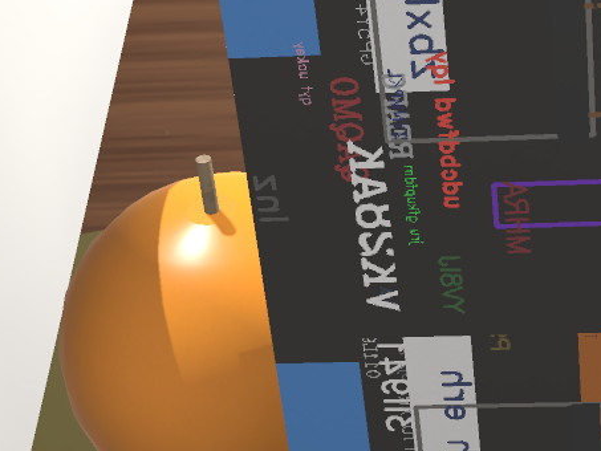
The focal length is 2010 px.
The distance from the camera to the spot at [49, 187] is 40.4 centimetres.
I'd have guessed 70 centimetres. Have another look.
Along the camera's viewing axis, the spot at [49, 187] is 40.4 centimetres out.
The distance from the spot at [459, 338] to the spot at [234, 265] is 7 centimetres.
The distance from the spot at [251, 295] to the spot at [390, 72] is 8.9 centimetres.
